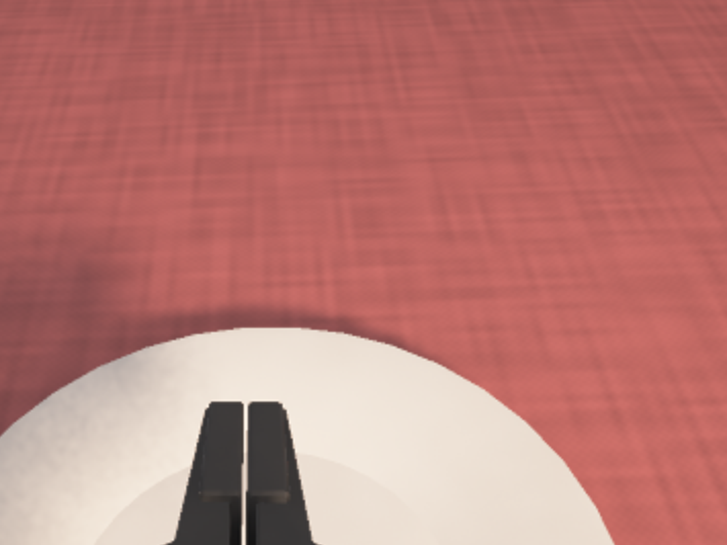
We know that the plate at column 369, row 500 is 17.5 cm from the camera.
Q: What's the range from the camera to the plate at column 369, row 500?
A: 17.5 cm
